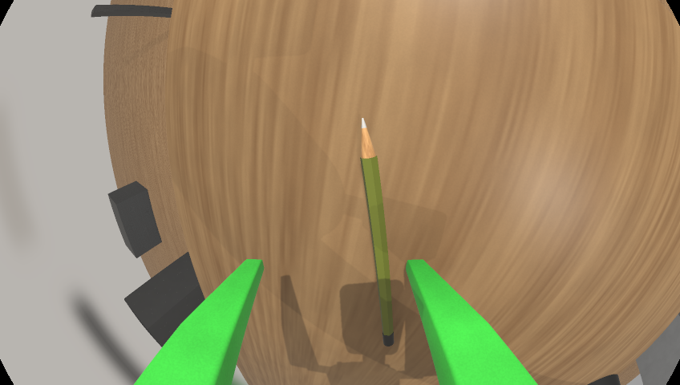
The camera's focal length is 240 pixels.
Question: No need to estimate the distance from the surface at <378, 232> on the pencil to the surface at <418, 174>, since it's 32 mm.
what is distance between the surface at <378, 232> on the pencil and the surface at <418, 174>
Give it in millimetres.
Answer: 32 mm

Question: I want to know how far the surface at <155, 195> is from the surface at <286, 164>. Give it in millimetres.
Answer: 2896 mm

